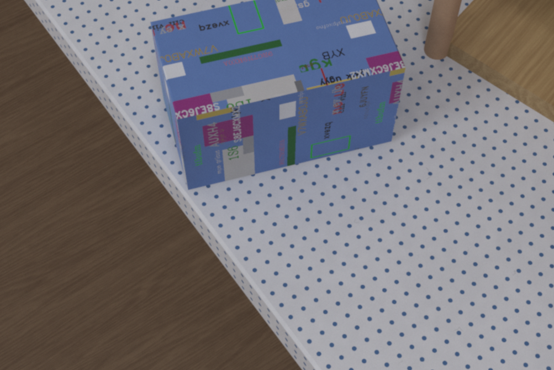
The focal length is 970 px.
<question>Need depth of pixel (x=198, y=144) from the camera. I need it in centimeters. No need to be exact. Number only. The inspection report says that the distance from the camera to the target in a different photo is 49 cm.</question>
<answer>53</answer>
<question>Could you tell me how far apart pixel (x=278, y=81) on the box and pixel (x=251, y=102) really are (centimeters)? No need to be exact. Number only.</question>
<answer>2</answer>
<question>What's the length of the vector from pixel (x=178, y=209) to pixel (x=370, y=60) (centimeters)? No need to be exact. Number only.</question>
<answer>112</answer>
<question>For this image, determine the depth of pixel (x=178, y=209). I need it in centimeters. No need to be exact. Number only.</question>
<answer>162</answer>
